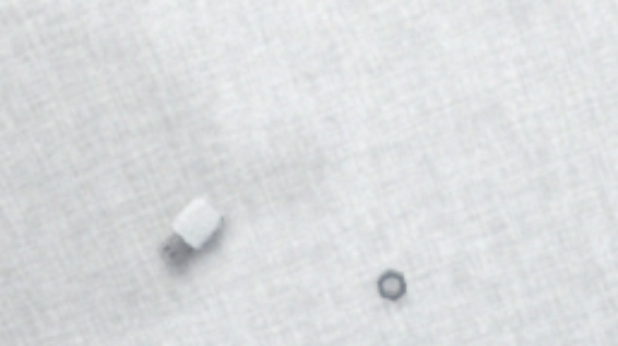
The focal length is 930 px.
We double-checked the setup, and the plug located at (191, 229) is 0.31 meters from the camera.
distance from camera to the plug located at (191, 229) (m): 0.31
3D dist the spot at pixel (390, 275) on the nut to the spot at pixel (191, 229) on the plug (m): 0.069
